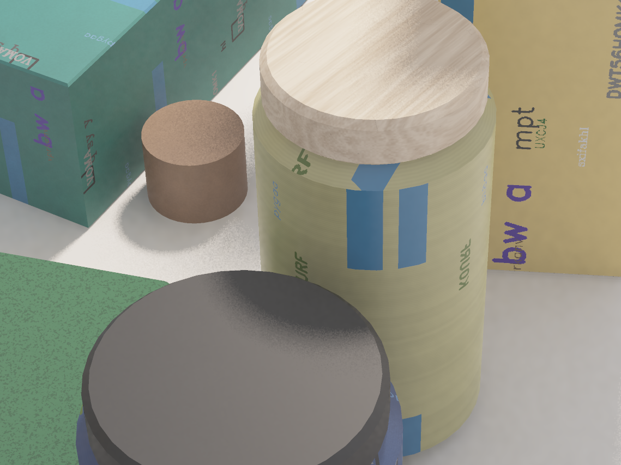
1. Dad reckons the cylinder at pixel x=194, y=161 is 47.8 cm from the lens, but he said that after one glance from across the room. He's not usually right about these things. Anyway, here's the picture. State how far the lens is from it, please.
61.5 cm, roughly.
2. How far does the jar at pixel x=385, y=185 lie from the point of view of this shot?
47.1 cm, roughly.
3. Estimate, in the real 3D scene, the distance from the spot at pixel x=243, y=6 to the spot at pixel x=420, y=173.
I'd say 22.4 cm.
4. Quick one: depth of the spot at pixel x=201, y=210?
62.8 cm.
